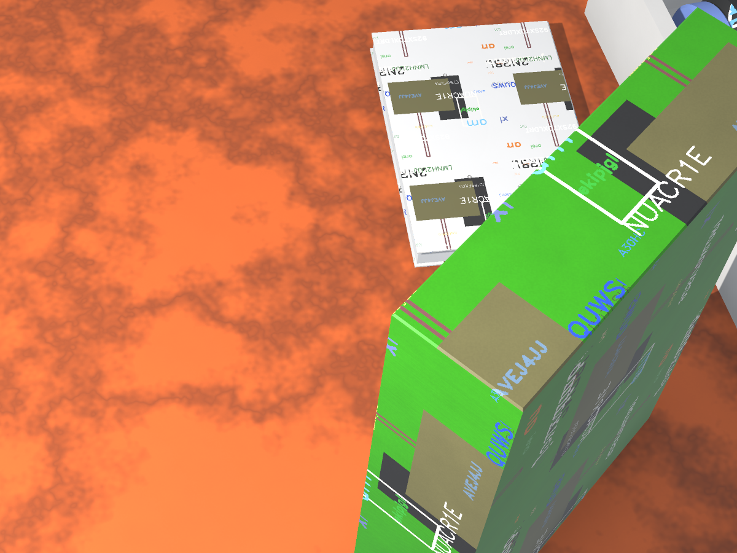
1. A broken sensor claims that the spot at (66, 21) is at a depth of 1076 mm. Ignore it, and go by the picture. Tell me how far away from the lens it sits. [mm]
940 mm
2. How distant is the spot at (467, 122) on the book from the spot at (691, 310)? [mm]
261 mm
